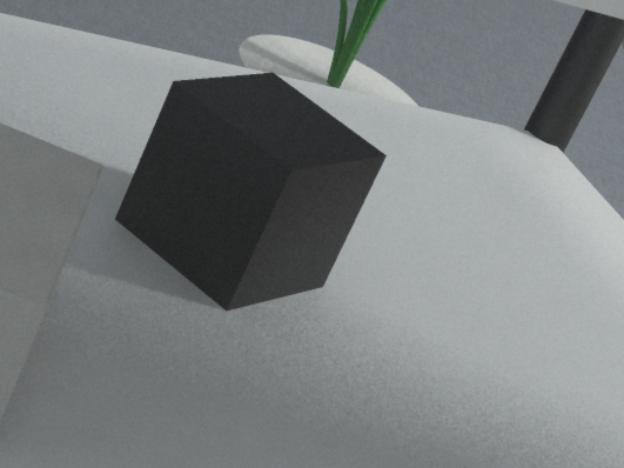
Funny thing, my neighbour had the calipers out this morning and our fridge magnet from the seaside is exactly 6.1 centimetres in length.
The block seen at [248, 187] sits 51.6 centimetres from the camera.
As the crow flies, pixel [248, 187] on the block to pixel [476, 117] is 79 centimetres.
